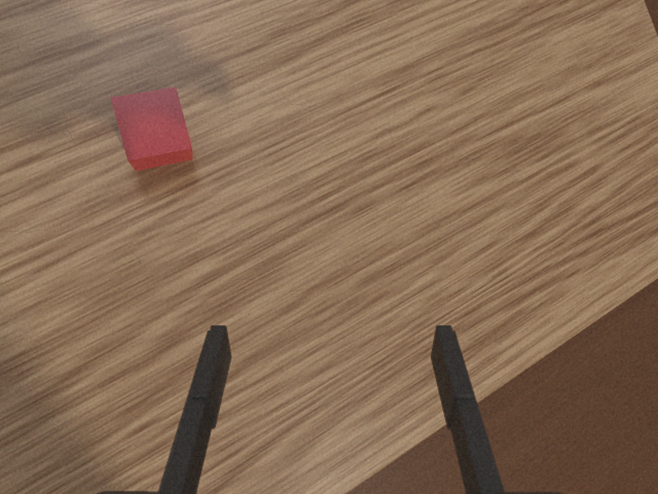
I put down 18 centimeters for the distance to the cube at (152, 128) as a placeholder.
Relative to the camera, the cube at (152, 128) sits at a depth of 23.6 centimeters.
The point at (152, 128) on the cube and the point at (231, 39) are 8.2 centimeters apart.
